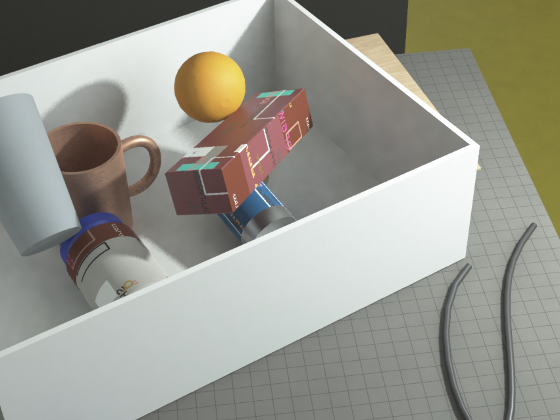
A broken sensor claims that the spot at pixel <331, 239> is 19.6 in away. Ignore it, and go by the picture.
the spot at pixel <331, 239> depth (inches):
31
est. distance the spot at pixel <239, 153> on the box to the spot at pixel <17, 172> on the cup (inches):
6.6
